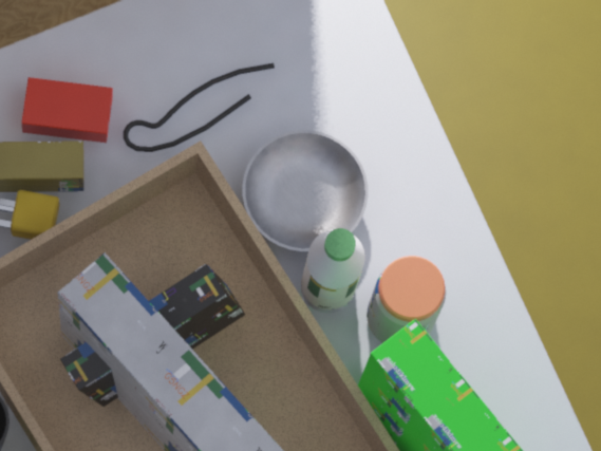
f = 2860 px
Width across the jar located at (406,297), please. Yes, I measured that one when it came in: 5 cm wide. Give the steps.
True size ≈ 5.0 cm (from the question)
There's nothing to calculate: the width is 5.0 cm.
